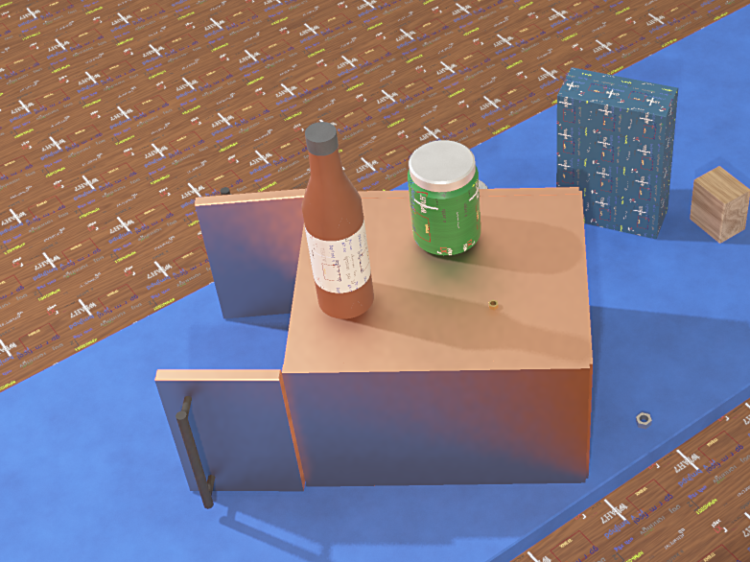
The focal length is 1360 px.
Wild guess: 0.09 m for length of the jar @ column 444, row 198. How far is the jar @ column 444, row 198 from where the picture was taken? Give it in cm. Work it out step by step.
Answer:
Actual size ≈ 12.4 cm
Edge pixels: (440, 140), (447, 254)
Size in pixels = √((447 − 440)² + (254 − 140)²) = 114 px
Distance from the camera = focal length × actual size ÷ size in pixels = 1360 × 12.4 ÷ 114 = 147.9 cm
